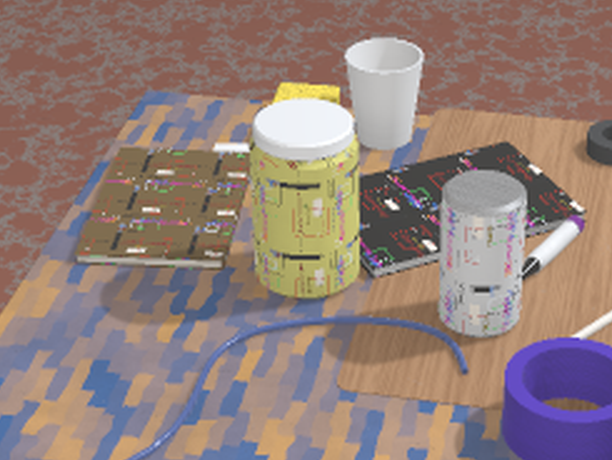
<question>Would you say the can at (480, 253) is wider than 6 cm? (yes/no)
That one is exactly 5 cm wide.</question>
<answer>no</answer>
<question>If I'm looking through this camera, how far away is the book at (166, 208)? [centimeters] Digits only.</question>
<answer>111</answer>
